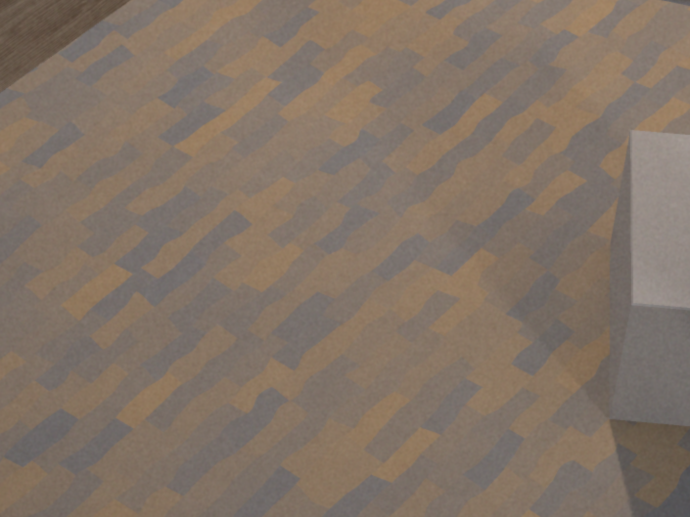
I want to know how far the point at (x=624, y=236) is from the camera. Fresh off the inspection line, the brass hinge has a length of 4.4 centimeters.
105.4 centimeters
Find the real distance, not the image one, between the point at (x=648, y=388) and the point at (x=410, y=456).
12.1 centimeters
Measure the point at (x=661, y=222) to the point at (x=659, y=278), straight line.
3.8 centimeters
